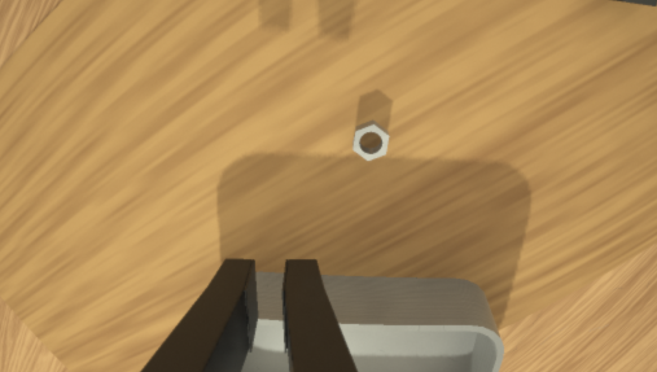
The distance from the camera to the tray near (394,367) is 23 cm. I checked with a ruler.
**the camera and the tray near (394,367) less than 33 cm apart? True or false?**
true

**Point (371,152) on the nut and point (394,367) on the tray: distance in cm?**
about 12 cm

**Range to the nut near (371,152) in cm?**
about 18 cm

